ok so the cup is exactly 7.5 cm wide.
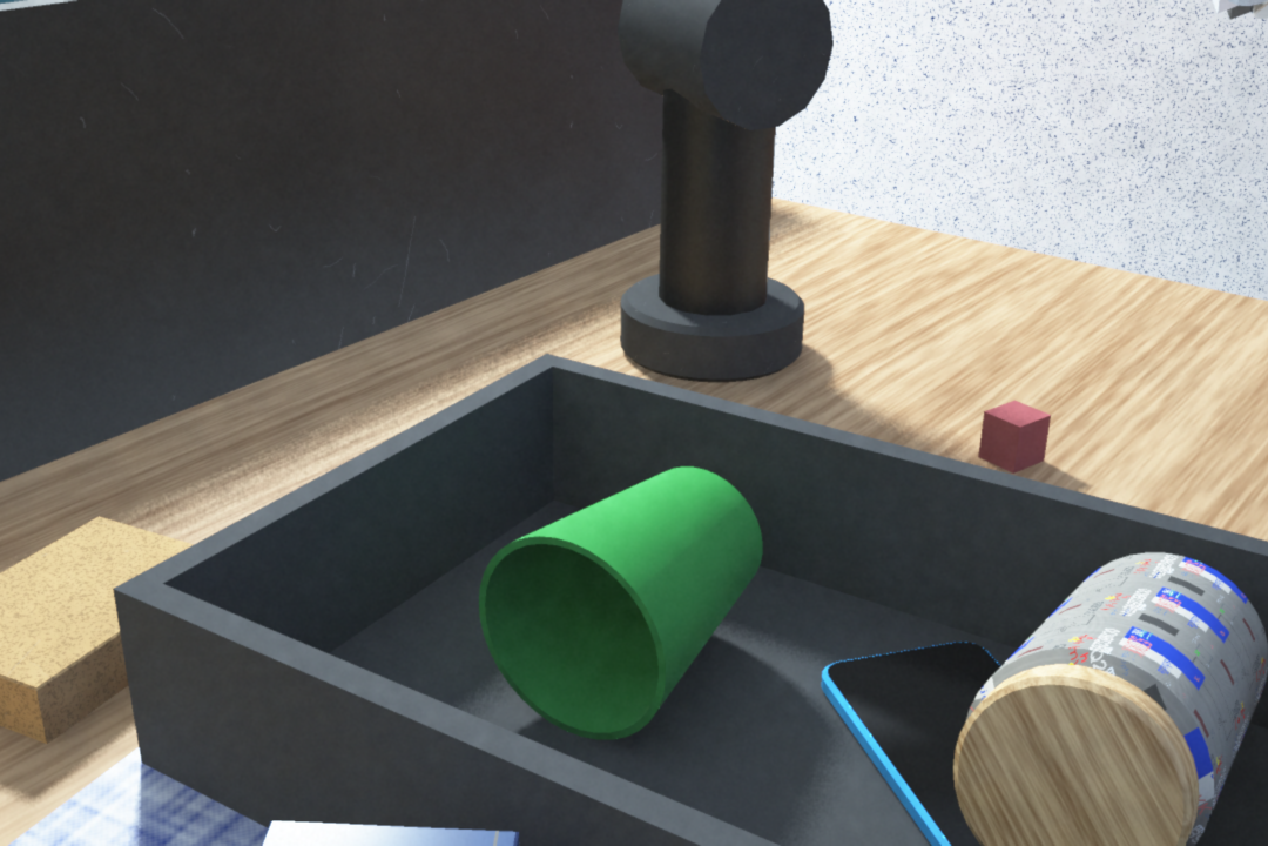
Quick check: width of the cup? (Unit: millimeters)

75

